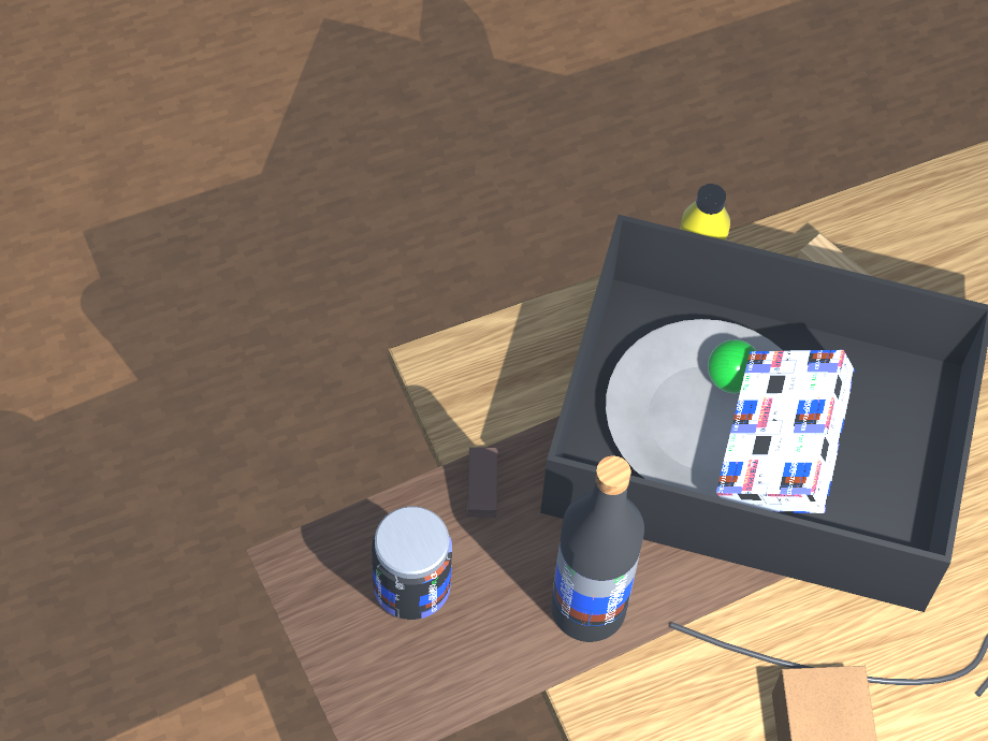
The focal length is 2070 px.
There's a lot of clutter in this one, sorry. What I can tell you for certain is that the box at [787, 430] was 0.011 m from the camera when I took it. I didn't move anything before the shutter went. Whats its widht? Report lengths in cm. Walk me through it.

0.011 m can't be right, so I'll go by the picture.
Depth ~ 208.4 cm
Opposite edges: (734, 415), (840, 437)
Size in pixels = sqrt((840 - 734)**2 + (437 - 415)**2) = 108 px
Physical size = depth * size in pixels / focal length = 208.4 * 108 / 2070 = 10.9 cm
